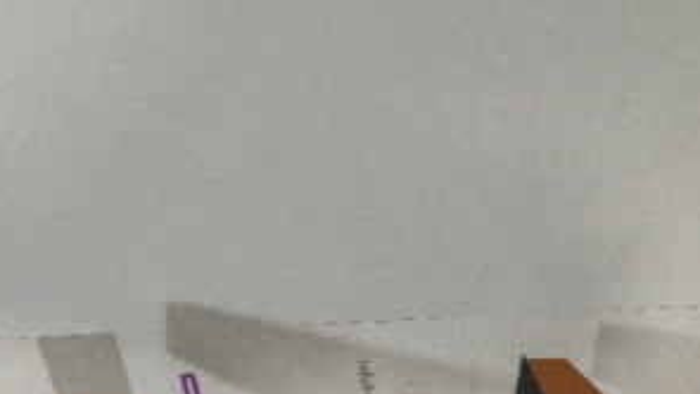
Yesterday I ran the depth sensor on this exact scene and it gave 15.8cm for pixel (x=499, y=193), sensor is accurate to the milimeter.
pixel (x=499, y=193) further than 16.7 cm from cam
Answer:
No
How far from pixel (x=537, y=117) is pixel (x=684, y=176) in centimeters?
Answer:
Approx. 3.1 cm
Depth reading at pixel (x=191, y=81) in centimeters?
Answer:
Approx. 15.7 cm
